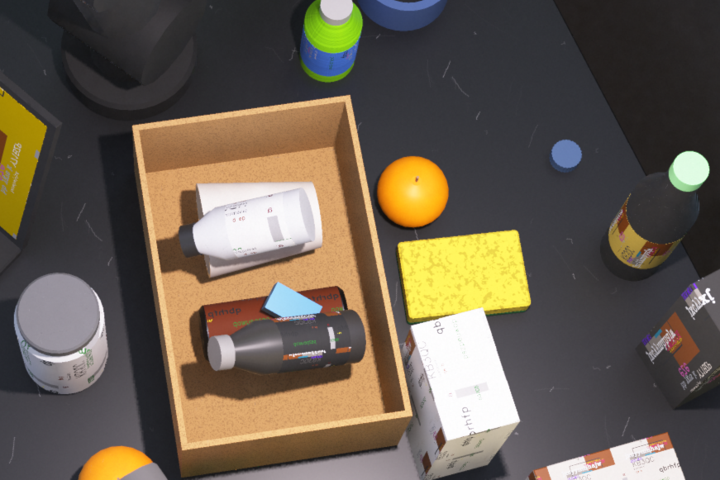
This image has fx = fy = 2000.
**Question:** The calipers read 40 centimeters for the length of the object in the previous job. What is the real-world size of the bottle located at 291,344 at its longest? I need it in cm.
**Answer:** 14 centimeters

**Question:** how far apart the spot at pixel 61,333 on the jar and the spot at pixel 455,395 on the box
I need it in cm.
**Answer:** 34 centimeters

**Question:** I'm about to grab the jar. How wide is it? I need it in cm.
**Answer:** 8 centimeters

